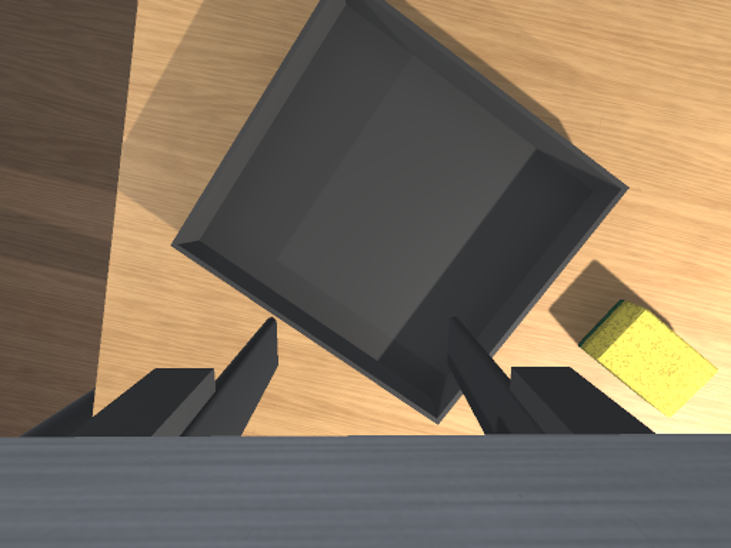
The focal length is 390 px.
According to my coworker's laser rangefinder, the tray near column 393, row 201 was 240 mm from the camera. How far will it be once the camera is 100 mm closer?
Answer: 140 mm.
